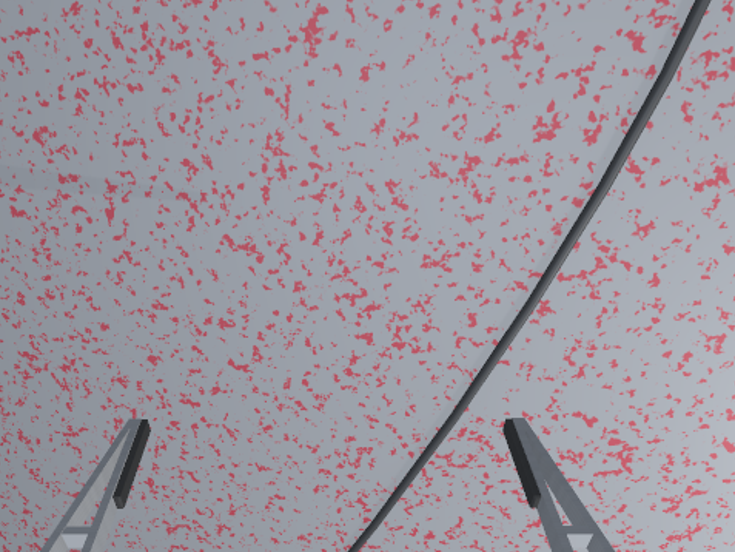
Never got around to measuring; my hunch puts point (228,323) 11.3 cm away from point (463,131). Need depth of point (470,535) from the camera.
I'd say 27.5 cm.

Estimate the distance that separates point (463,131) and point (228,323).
Roughly 13.2 cm in a straight line.

